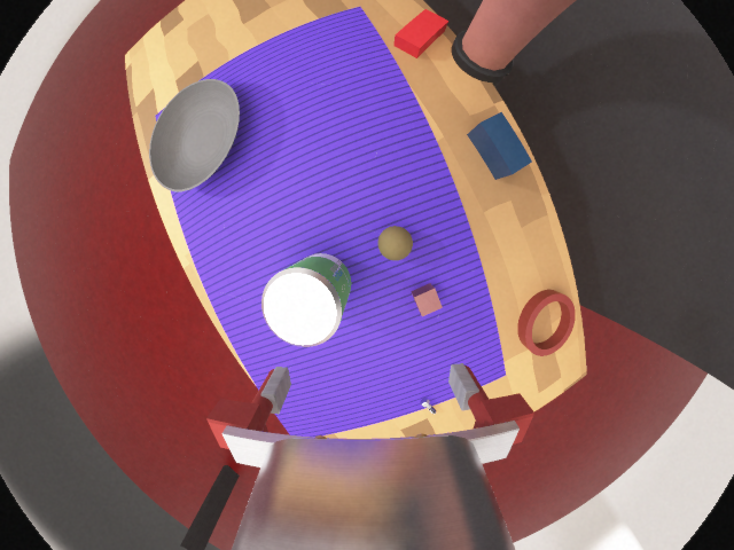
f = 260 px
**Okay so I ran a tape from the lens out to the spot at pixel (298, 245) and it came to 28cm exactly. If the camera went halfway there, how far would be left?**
That would be 14cm.

